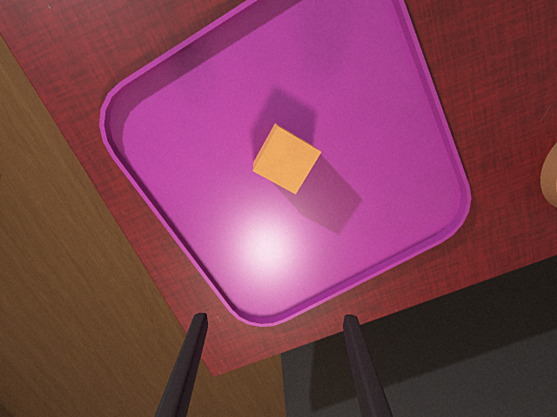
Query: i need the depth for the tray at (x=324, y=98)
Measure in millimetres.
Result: 264 millimetres
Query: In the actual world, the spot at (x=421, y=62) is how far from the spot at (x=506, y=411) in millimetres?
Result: 565 millimetres
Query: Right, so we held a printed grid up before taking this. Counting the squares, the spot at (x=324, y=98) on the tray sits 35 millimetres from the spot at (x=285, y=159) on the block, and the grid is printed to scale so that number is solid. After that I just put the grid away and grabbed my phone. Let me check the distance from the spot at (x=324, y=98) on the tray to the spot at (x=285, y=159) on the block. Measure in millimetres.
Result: 35 millimetres
